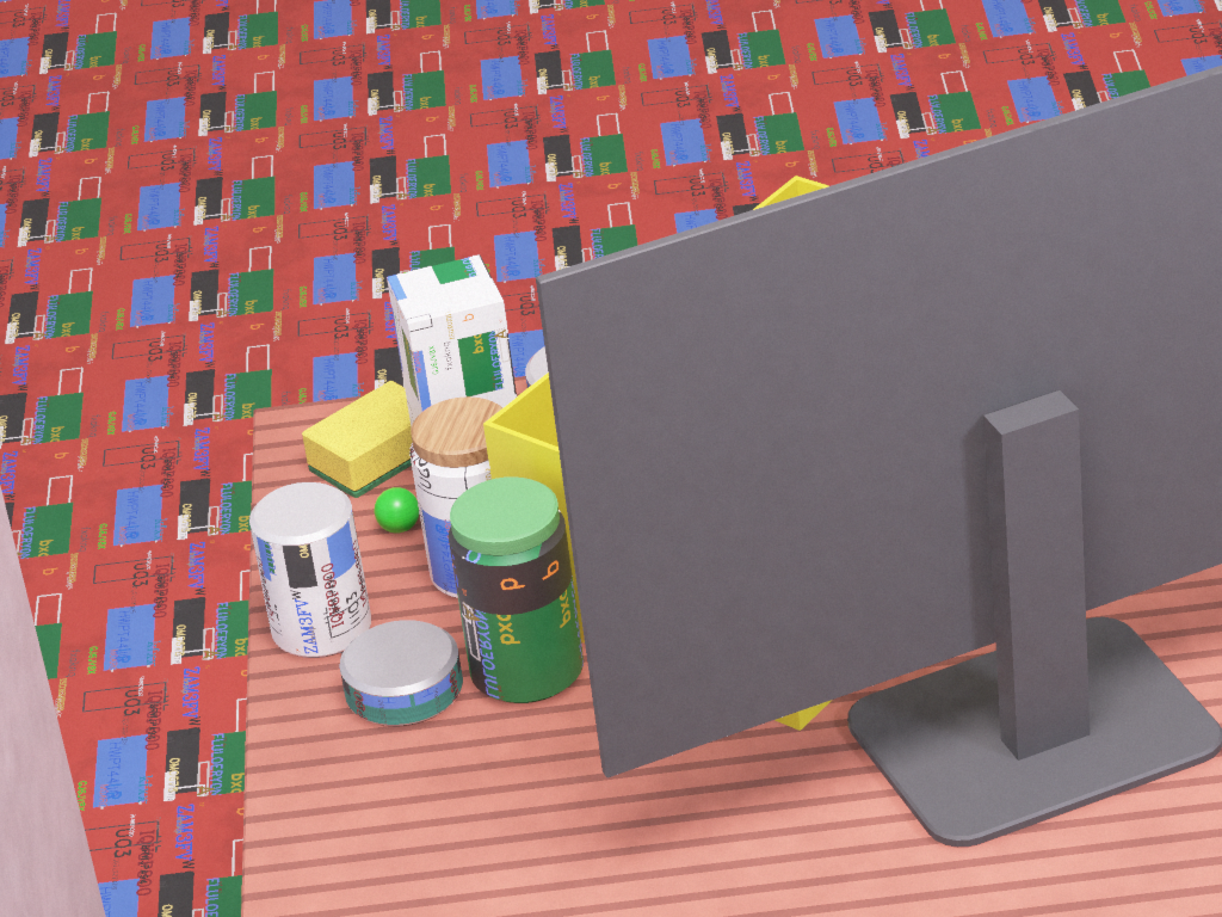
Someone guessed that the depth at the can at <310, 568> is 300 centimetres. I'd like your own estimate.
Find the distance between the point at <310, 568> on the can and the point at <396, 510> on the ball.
16 centimetres.
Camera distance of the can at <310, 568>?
262 centimetres.
